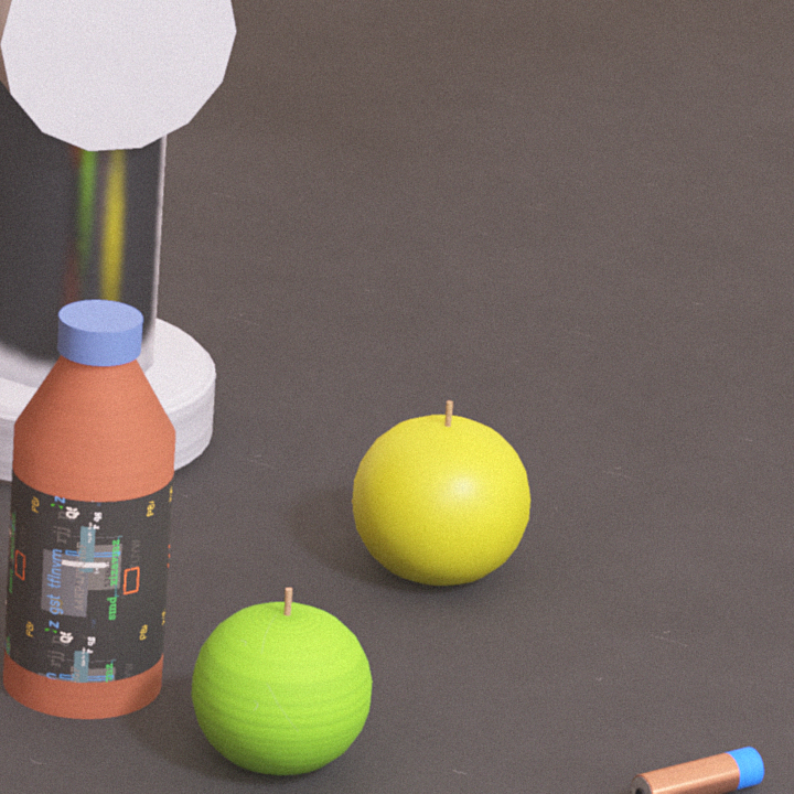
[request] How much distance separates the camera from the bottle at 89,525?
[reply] About 1.57 m.
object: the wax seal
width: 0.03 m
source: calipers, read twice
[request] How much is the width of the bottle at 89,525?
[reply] About 0.06 m.
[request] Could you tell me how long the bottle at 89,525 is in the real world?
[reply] About 0.16 m.
